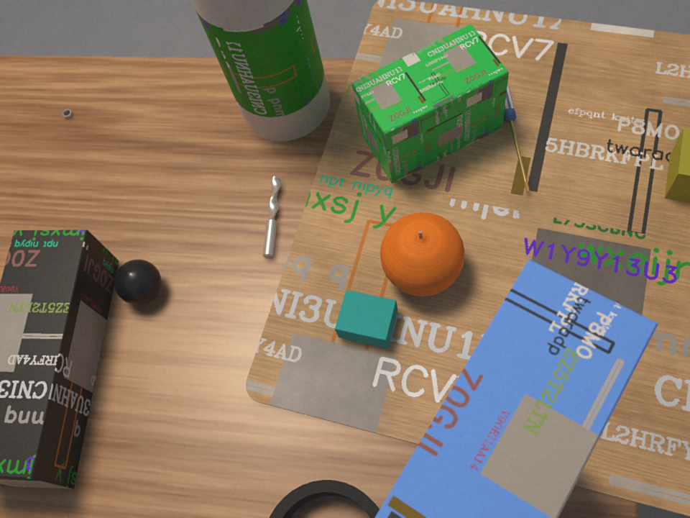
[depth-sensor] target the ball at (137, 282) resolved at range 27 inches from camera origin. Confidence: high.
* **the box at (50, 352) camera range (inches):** 24.9
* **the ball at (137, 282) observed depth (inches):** 27
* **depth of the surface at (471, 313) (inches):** 26.4
